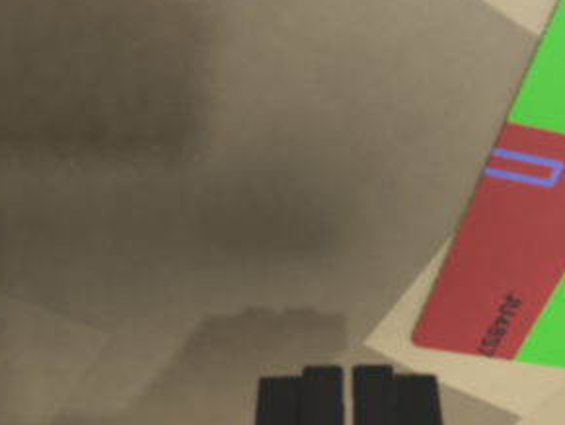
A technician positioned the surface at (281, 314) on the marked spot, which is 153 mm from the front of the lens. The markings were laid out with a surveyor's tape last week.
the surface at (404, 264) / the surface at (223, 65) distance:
53 mm
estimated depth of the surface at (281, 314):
153 mm
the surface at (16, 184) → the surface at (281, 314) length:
56 mm
